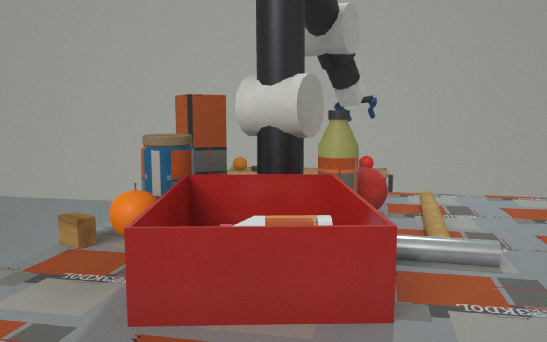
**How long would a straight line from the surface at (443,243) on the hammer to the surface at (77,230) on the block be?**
40.8 cm

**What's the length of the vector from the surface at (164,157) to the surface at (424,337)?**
41.8 cm

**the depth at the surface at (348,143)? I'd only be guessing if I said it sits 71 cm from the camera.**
65.9 cm

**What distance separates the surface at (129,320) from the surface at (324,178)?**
35.5 cm

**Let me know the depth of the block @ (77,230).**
55.8 cm

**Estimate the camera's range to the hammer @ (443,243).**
50.3 cm

